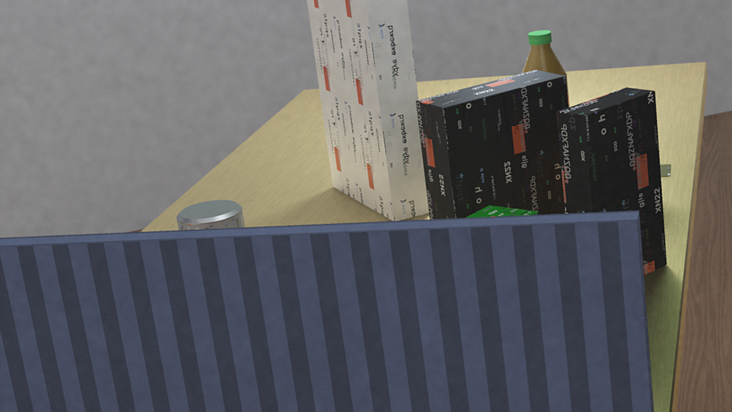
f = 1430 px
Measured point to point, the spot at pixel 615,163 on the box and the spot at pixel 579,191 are 5 cm apart.
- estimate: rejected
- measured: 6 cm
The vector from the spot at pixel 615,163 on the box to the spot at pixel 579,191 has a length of 6 cm.
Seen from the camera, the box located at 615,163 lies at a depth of 187 cm.
